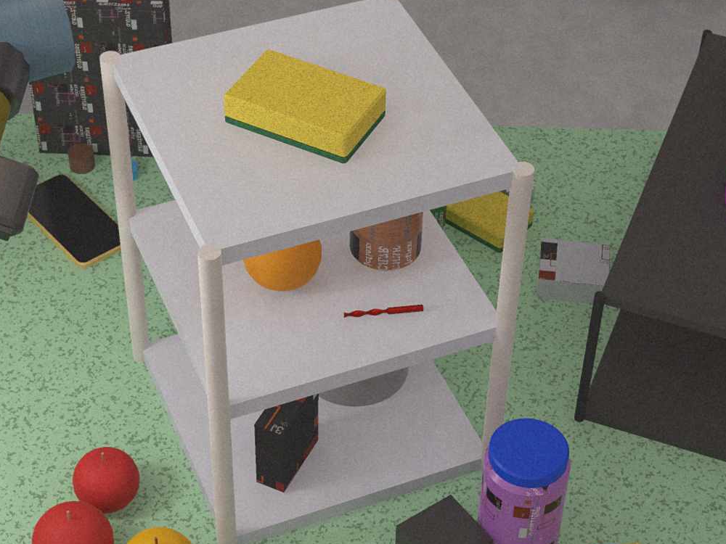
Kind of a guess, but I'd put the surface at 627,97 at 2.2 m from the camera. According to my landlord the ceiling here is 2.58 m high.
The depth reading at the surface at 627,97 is 3.07 m.
